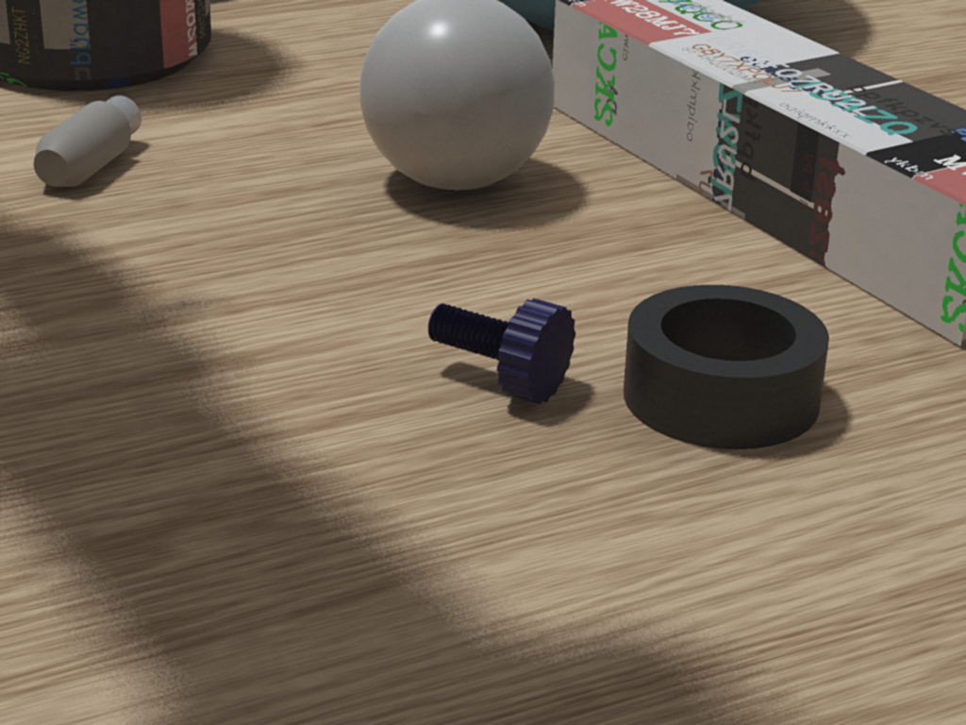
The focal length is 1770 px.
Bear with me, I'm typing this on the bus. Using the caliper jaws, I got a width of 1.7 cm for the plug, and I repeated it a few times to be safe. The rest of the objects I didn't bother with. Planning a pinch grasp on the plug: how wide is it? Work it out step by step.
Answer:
Physical size ≈ 1.7 cm (as stated)
There's nothing to calculate: the width is 1.7 cm.
